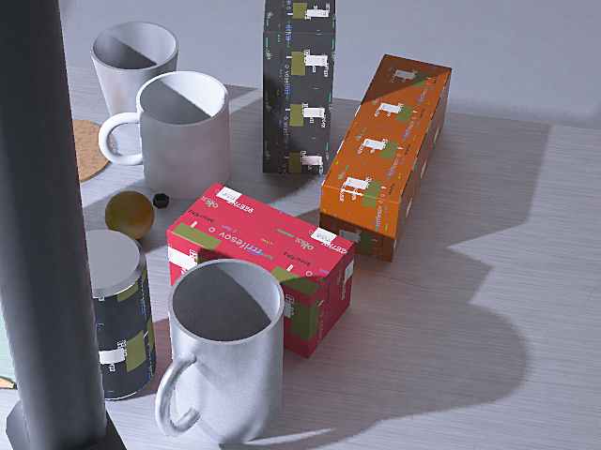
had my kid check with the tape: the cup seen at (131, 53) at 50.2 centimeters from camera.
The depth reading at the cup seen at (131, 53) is 50.2 centimeters.
